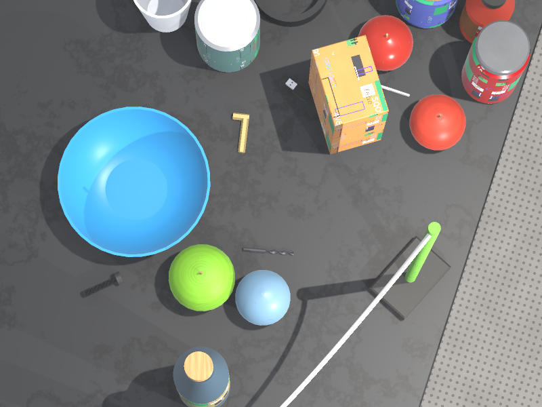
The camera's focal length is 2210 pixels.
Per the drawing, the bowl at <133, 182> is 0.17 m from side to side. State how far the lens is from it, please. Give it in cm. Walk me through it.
Real span = 17.0 cm, as given
Edge pixels: (57, 181), (209, 181)
Apparent span = 209 − 57 = 152 px
Depth = focal length × real span / apparent span = 2210 × 17.0 / 152 = 247.2 cm
